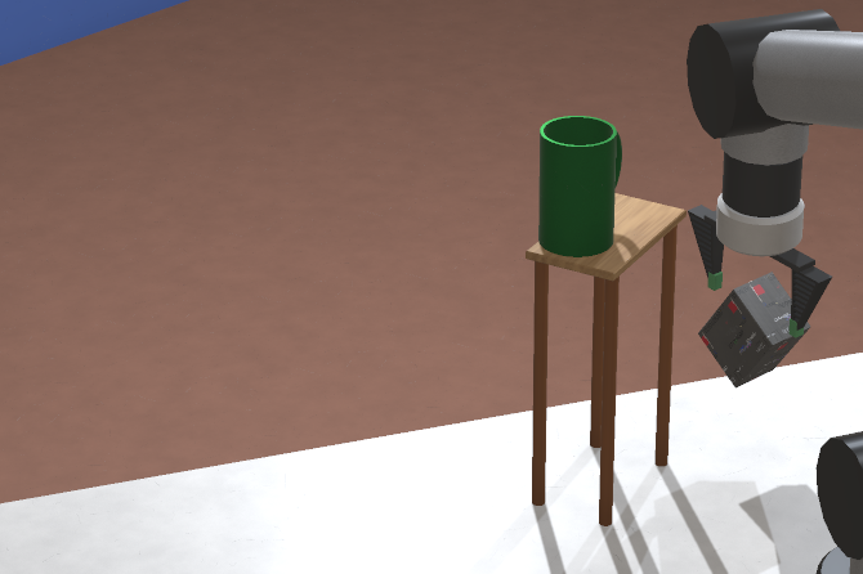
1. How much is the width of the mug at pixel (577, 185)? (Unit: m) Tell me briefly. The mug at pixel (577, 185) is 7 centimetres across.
The width across the mug at pixel (577, 185) works out to 0.07 m.
